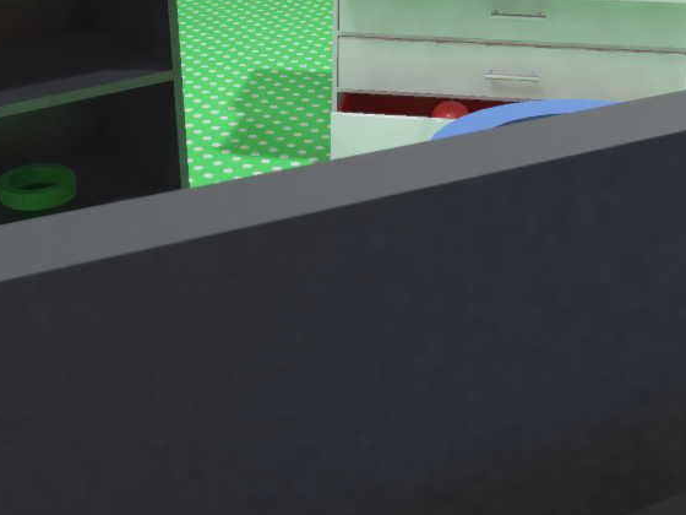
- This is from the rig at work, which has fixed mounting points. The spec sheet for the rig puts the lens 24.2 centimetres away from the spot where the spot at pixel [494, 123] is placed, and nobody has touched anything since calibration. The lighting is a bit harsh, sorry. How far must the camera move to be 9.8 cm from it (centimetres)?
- 14.4 cm
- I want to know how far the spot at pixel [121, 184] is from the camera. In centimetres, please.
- 125.1 cm
